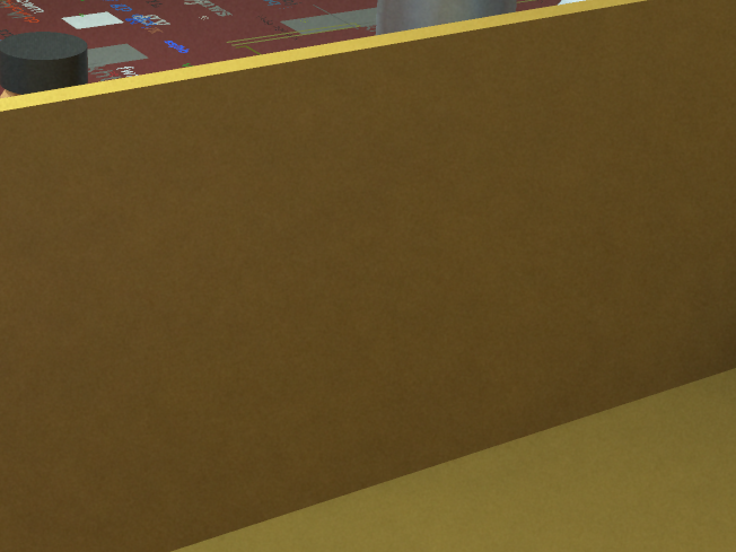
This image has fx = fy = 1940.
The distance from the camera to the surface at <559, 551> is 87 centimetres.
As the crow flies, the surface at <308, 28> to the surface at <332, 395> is 71.1 centimetres.
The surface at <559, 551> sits 87 centimetres from the camera.
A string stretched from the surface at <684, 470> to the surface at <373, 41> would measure 27.2 centimetres.
